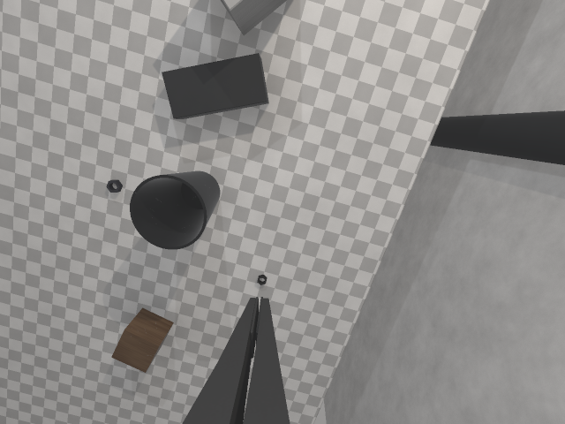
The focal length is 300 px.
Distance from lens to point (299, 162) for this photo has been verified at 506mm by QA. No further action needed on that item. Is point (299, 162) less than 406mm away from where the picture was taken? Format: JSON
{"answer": false}
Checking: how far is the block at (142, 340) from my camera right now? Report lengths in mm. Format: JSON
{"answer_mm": 535}
